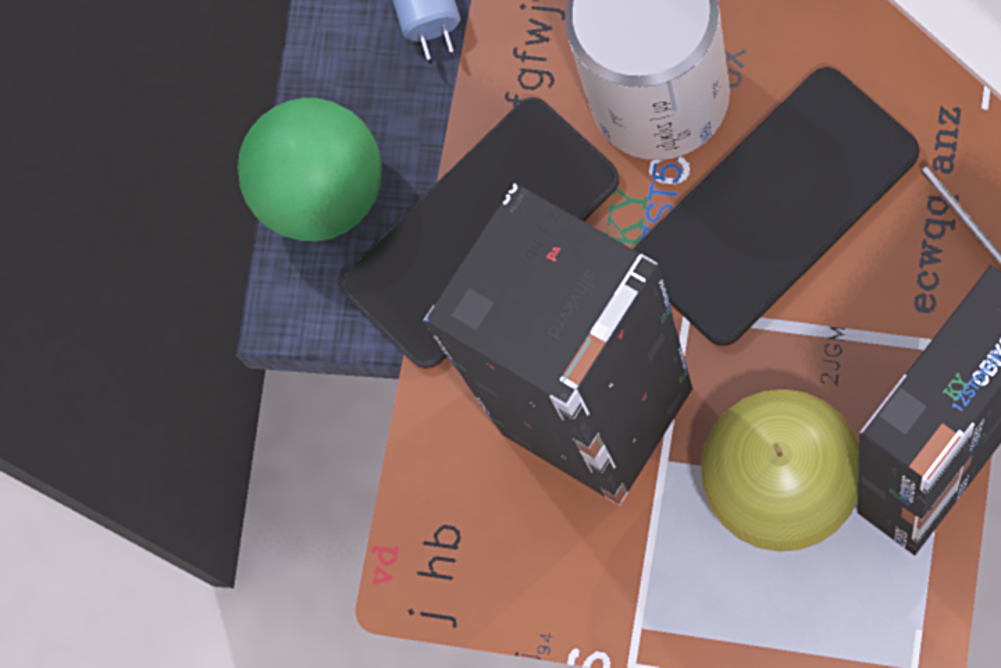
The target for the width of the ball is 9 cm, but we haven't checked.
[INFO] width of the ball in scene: 7 cm
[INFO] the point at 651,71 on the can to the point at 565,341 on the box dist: 19 cm
